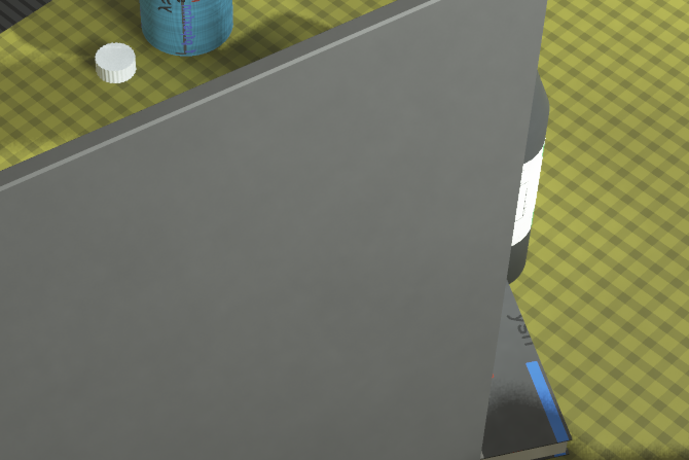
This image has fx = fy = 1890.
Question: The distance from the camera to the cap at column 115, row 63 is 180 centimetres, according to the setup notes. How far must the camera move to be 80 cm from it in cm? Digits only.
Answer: 100

